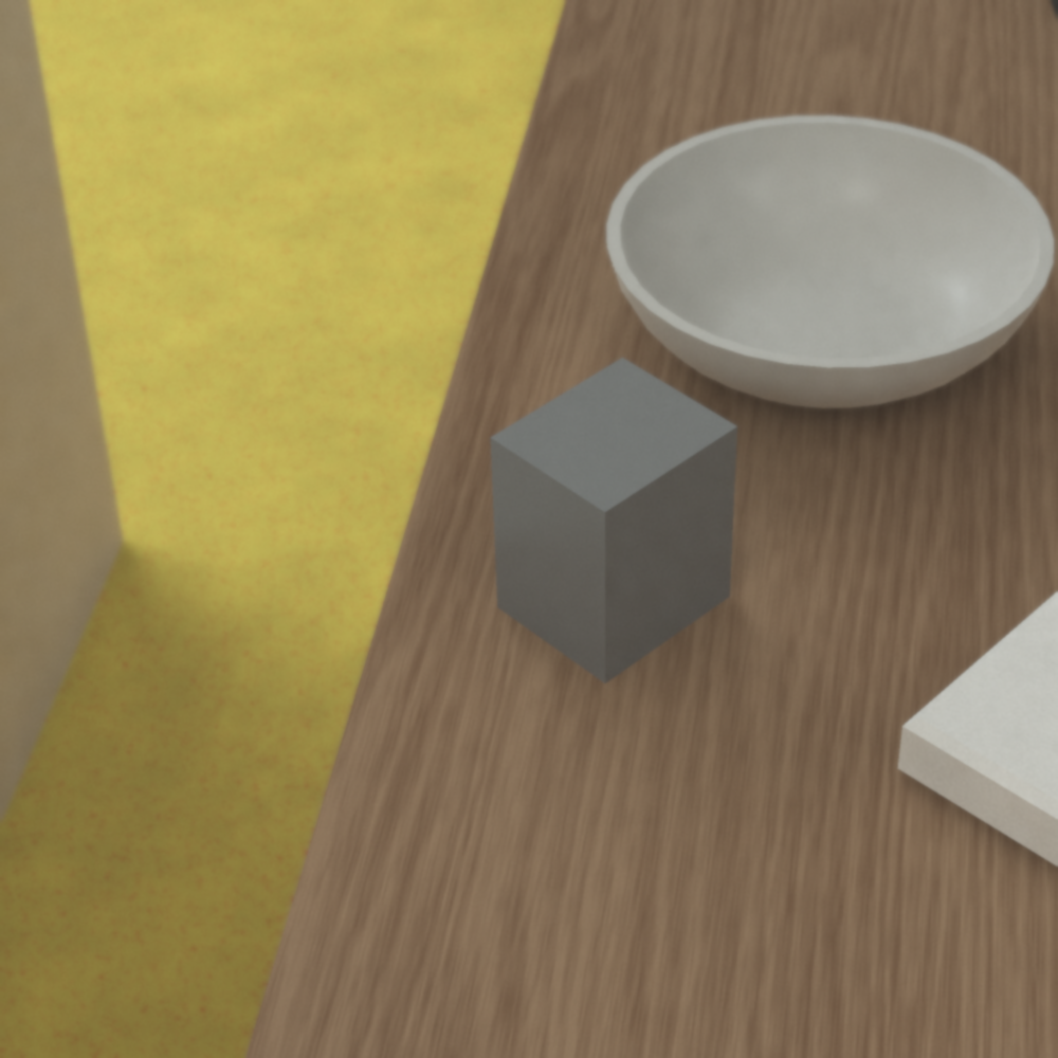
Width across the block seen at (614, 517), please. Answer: 4.6 centimeters.
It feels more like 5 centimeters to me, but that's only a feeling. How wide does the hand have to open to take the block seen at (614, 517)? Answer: 4.6 centimeters.
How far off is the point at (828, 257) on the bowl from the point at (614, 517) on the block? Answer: 14.8 centimeters.
